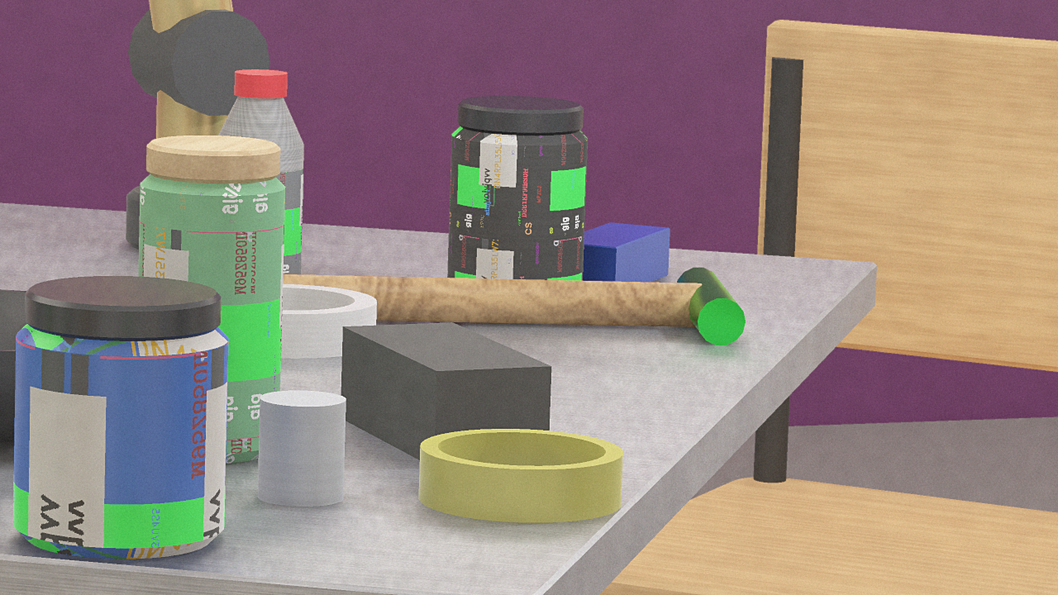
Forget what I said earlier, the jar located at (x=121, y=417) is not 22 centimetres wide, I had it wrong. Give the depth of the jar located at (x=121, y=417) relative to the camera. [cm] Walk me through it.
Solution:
Physical size ~ 8.8 cm
Edges: (15, 415), (226, 419)
Size in pixels = sqrt((226 - 15)**2 + (419 - 415)**2) = 211 px
Focal length ~ 4120 px
Distance from the camera = focal length * physical size / size in pixels = 4120 * 8.8 / 211 = 171.8 cm
